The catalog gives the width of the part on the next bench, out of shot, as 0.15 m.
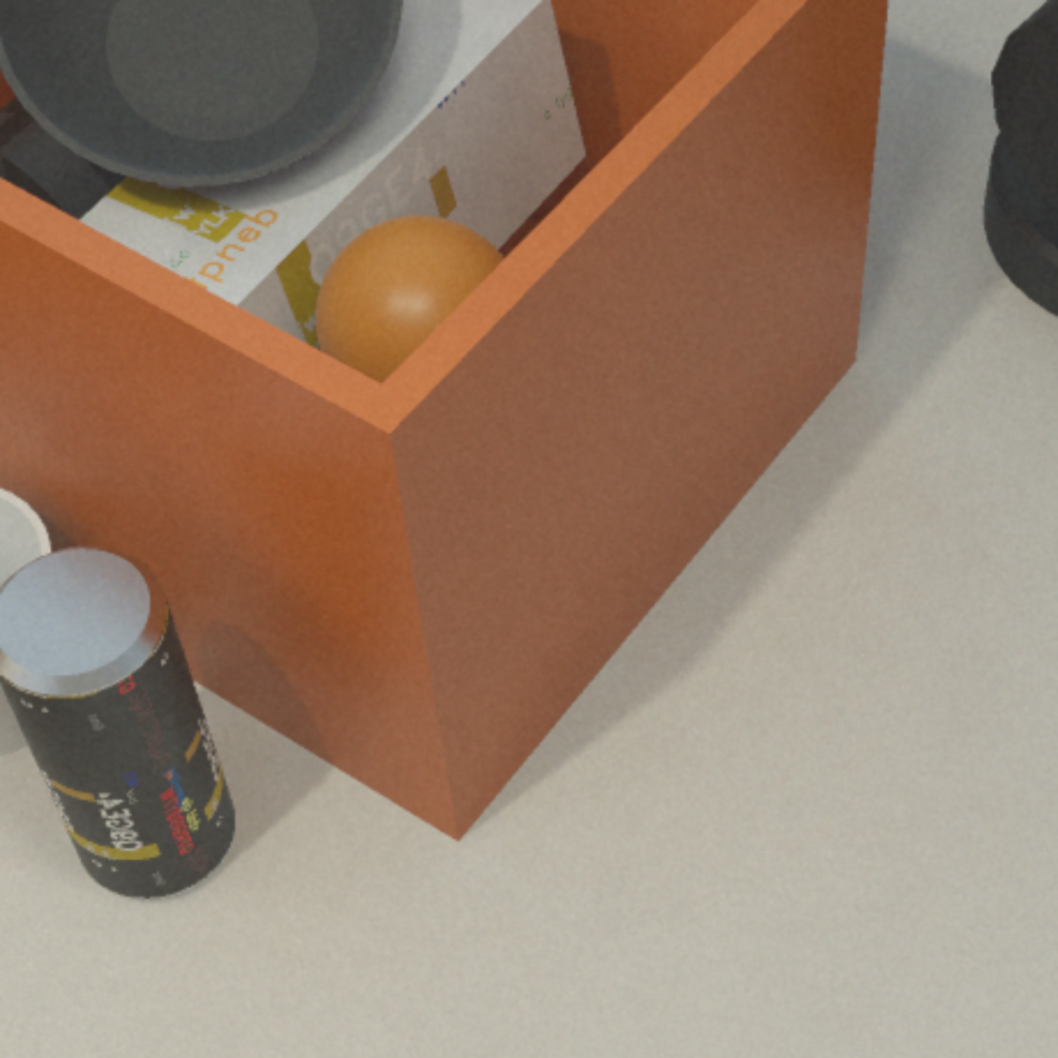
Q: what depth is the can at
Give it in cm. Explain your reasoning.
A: Actual size ≈ 5.1 cm
Edges: (31, 750), (198, 695)
Size in pixels = √((198 − 31)² + (750 − 695)²) = 176 px
Focal length ≈ 2280 px
Depth = focal length × actual size ÷ size in pixels = 2280 × 5.1 ÷ 176 = 66.1 cm
